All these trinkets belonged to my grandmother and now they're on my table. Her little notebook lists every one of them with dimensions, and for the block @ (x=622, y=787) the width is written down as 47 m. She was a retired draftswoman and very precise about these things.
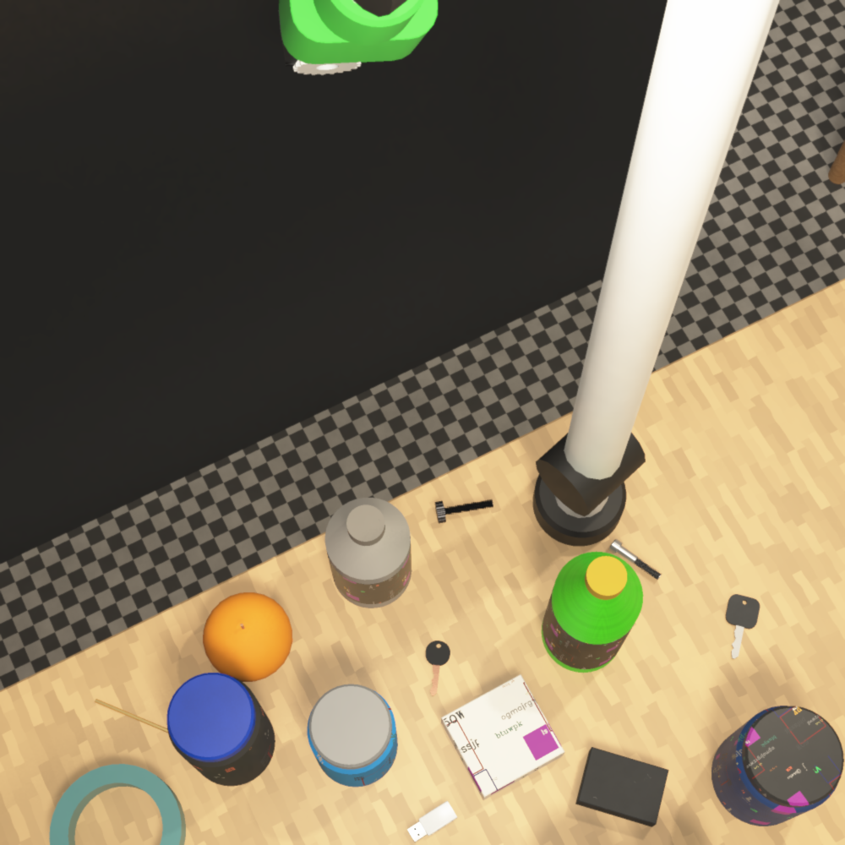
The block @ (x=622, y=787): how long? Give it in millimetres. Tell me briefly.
Approximately 66 mm.
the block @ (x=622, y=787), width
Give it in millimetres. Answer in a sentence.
That 47 m doesn't fit this picture. I'd estimate 47 mm.
